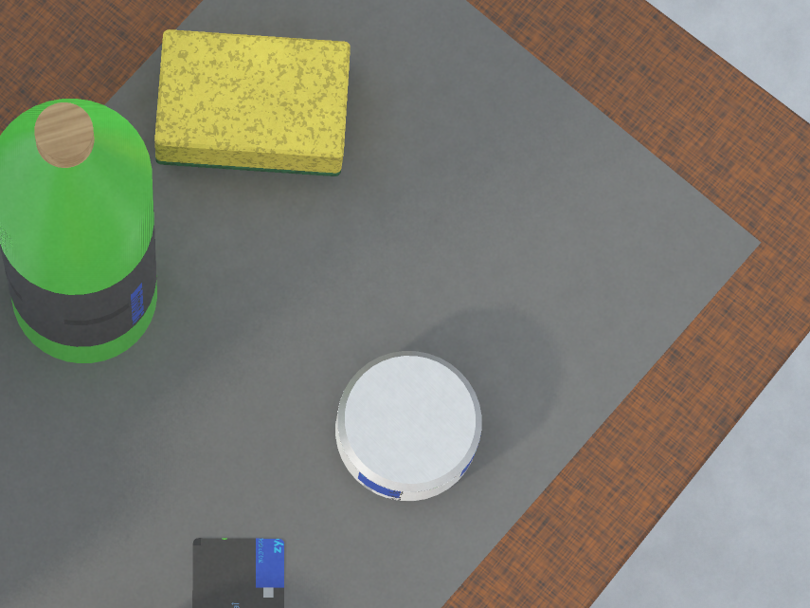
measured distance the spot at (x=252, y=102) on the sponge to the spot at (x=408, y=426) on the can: 0.22 meters
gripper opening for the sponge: 0.11 meters
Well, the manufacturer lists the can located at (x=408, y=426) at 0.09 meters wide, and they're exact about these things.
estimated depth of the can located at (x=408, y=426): 2 meters
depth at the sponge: 2.05 meters
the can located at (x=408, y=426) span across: 0.09 meters
